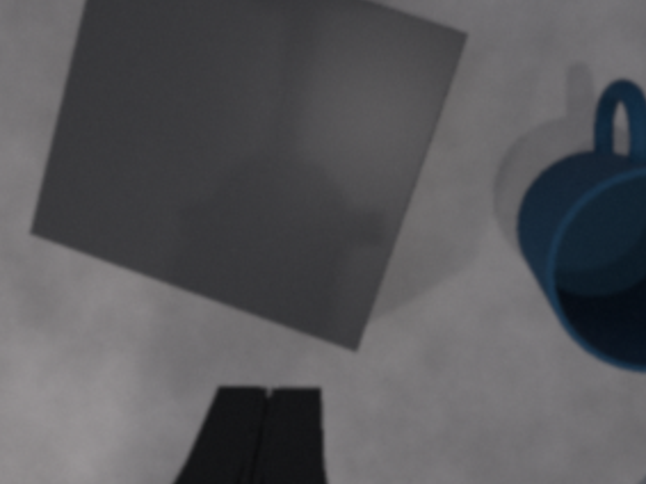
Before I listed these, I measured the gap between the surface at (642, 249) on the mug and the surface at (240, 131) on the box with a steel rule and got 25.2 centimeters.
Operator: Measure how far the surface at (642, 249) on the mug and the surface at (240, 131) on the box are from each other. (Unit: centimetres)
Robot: 25.2 centimeters
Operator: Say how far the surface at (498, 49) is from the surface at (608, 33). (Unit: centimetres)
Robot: 6.4 centimeters
